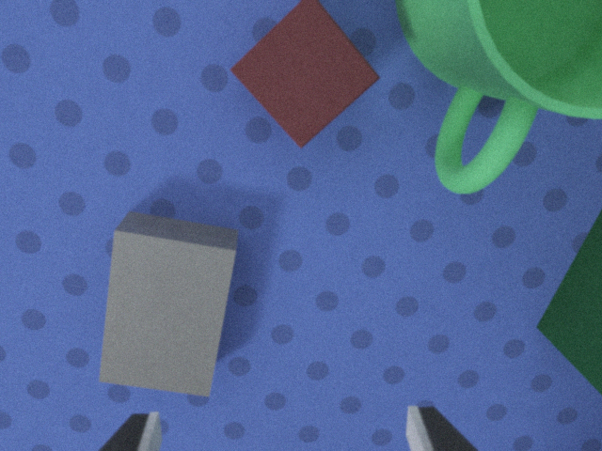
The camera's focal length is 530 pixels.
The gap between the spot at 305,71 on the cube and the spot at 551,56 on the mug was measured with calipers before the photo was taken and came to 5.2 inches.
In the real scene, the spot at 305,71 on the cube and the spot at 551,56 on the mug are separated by 5.2 inches, point to point.
